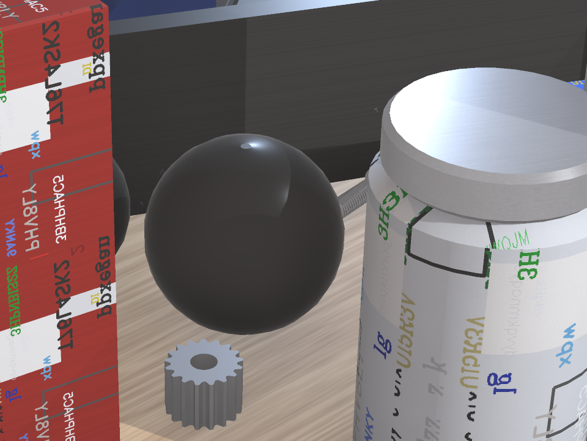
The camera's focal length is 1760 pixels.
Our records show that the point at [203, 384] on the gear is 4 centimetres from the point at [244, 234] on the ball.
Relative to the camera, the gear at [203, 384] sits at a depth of 45 centimetres.
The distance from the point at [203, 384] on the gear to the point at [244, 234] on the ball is 4 centimetres.
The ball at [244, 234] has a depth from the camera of 46 centimetres.
